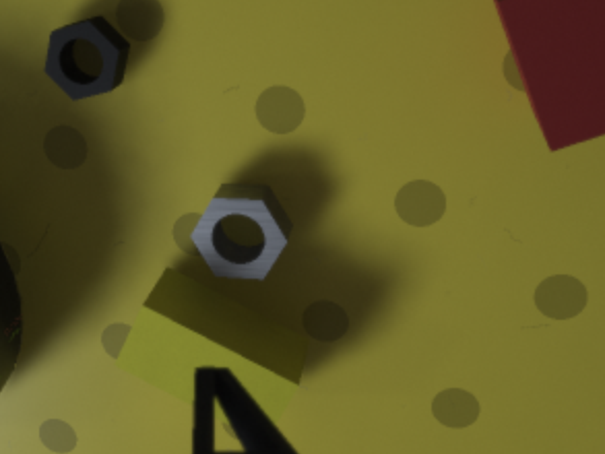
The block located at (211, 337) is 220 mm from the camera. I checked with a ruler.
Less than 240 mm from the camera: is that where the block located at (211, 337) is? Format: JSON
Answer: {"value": true}
